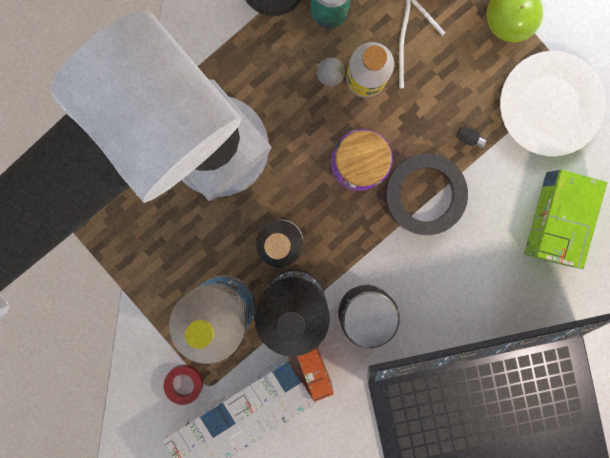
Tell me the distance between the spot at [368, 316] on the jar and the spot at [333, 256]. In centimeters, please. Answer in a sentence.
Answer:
The distance is about 13 centimeters.
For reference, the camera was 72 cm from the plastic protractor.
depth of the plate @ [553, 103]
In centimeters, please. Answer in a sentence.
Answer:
It's roughly 126.3 centimeters from the lens.
